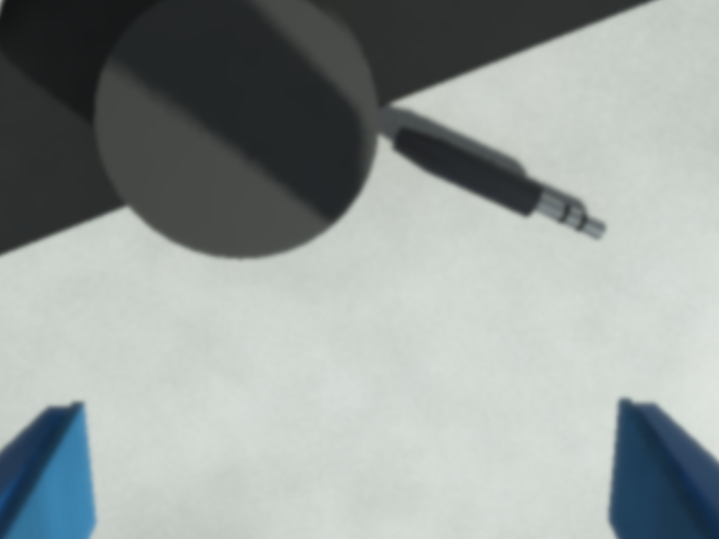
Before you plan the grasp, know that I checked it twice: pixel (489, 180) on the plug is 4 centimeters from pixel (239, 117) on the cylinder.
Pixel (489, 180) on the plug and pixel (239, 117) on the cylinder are 4 centimeters apart.
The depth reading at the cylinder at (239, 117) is 10.8 centimeters.
